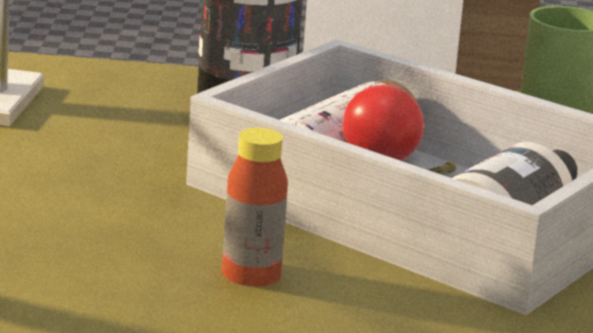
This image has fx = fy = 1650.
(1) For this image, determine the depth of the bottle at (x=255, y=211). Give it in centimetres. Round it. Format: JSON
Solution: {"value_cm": 113}
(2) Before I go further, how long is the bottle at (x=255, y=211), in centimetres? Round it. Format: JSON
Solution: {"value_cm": 11}
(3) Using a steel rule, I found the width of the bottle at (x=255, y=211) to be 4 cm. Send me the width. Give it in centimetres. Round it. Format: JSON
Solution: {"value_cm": 4}
